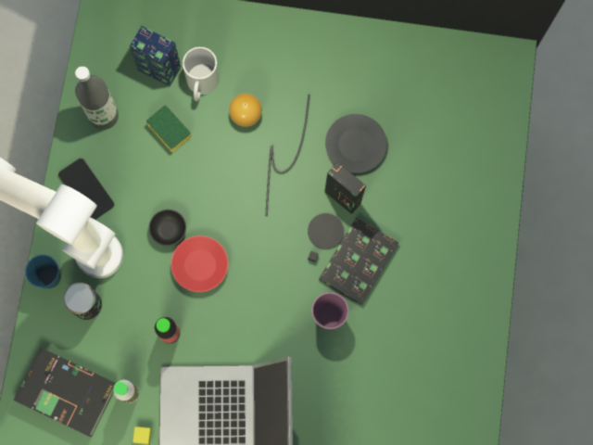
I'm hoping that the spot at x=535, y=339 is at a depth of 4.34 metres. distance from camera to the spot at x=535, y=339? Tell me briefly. The spot at x=535, y=339 sits about 3.23 metres away.
